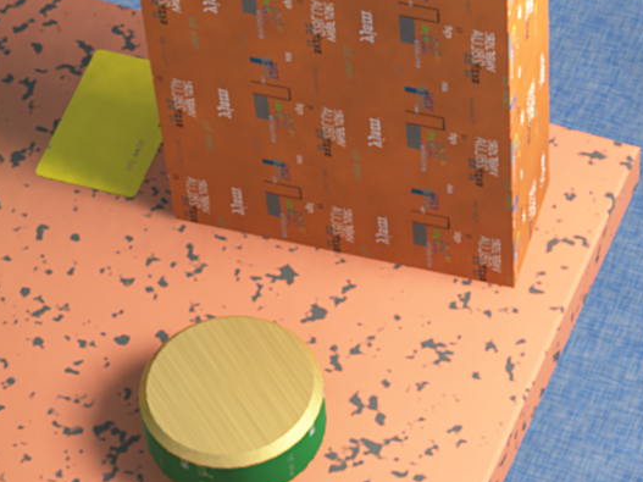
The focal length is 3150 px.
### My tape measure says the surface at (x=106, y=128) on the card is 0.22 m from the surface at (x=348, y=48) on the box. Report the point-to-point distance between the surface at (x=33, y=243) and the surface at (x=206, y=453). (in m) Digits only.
0.18

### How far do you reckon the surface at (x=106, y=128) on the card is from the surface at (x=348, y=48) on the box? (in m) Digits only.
0.22

